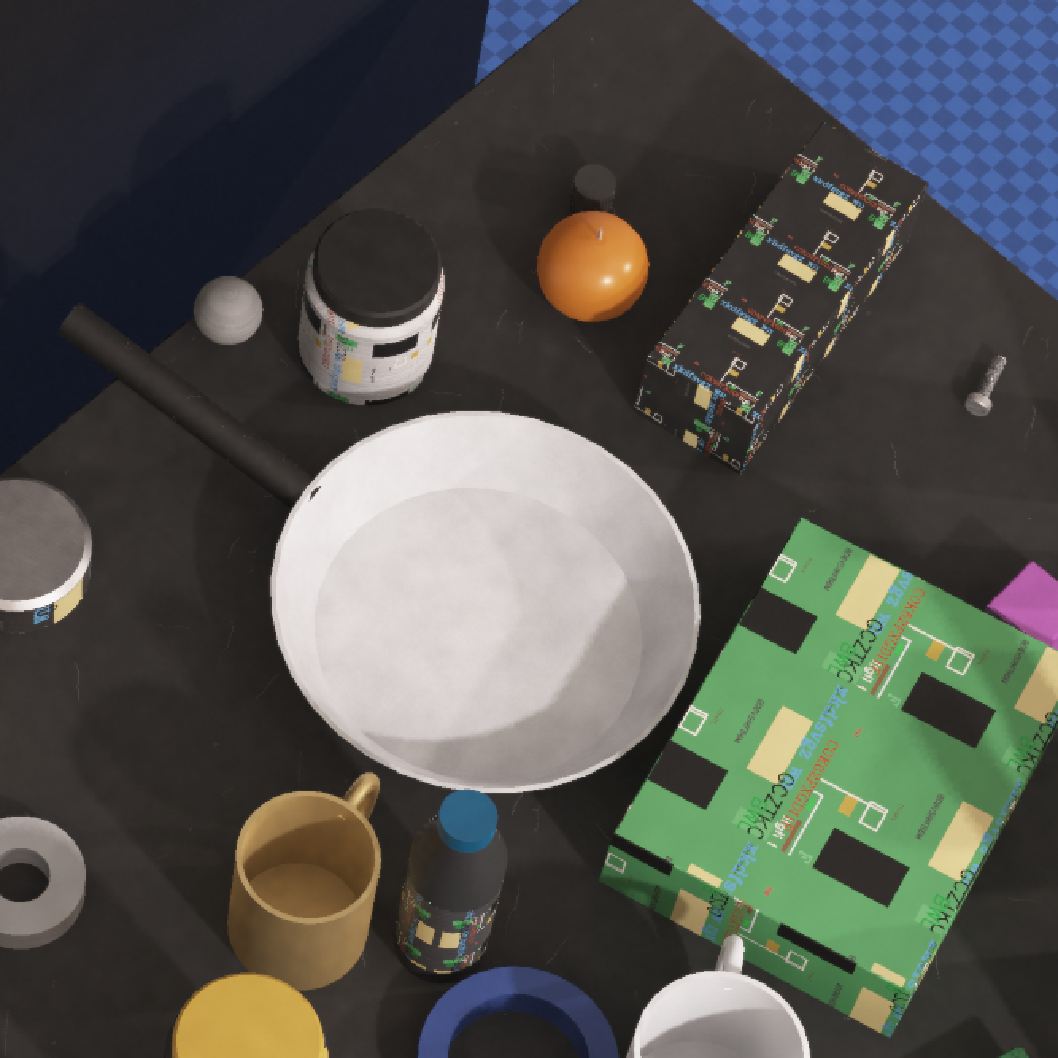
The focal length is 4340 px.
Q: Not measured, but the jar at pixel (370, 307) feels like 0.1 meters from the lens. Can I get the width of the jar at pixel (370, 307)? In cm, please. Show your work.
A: Distance: about 245.5 cm
Edges: (304, 295), (437, 318)
Span in the image = sqrt((437 - 304)^2 + (318 - 295)^2) = 135 px
Physical span = distance * span in the image / focal length = 245.5 * 135 / 4340 = 7.6 cm
